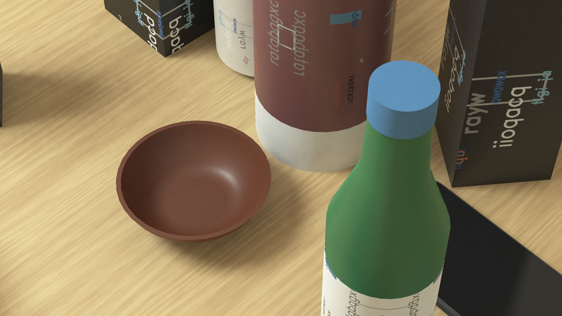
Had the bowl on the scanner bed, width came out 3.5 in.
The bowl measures 3.5 in across.
